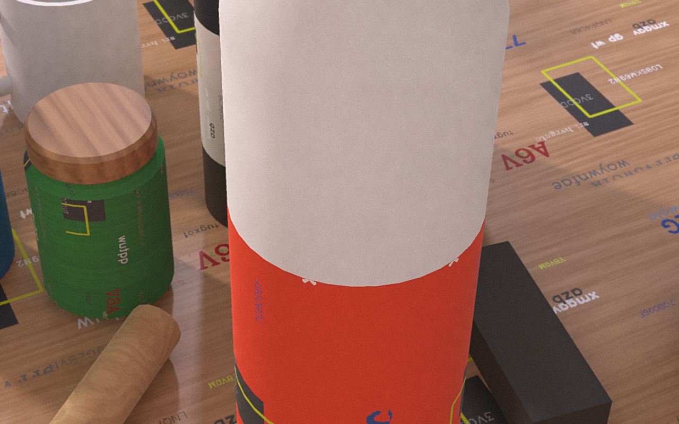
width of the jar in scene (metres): 0.06
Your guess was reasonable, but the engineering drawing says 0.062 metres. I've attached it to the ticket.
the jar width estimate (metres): 0.062
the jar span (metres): 0.111
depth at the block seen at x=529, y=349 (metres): 0.614
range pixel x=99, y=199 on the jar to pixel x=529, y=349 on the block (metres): 0.203
